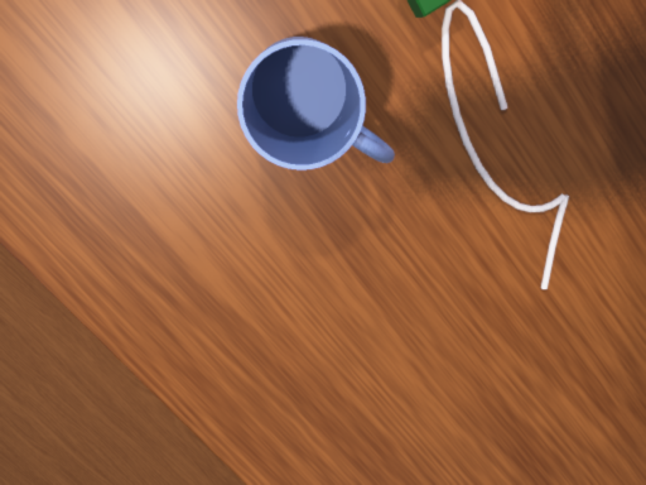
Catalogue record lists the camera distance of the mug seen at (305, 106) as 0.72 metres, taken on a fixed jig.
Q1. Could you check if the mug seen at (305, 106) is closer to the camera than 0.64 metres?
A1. No.

